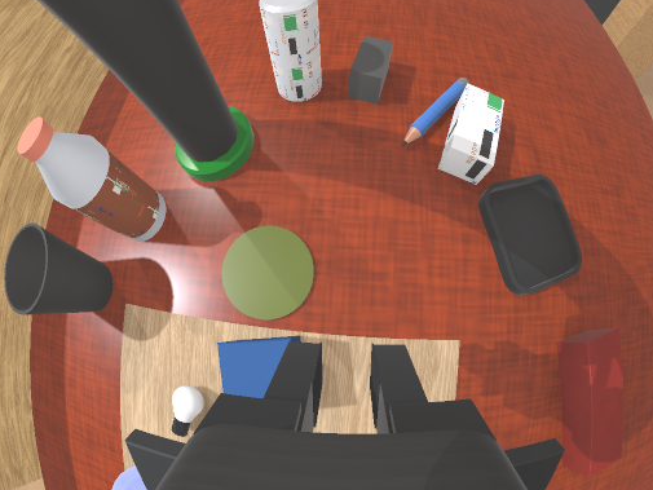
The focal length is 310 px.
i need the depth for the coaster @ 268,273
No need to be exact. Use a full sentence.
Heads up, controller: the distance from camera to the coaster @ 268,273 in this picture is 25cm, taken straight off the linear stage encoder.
The camera sees the coaster @ 268,273 at a depth of 25cm.
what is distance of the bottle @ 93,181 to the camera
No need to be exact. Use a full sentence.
The distance between the lens and the bottle @ 93,181 is 17cm.
